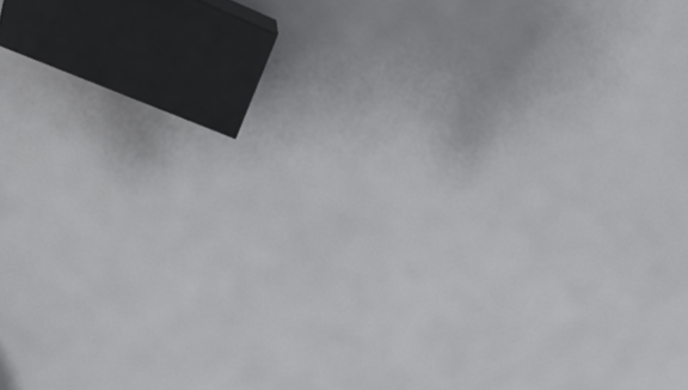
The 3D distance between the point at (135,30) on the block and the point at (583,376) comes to 8.1 in.
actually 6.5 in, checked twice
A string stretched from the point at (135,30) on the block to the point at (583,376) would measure 6.5 in.
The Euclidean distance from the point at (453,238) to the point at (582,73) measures 2 in.
